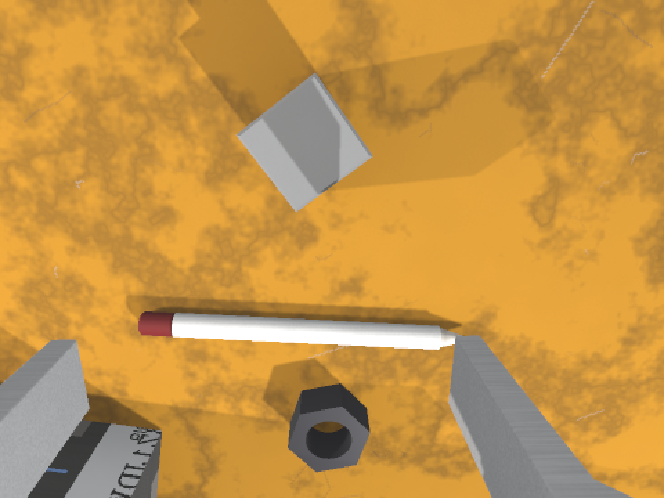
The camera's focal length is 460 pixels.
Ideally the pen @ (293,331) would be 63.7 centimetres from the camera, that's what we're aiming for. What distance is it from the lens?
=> ~19.3 centimetres
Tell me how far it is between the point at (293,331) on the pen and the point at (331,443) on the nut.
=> ~6.2 centimetres
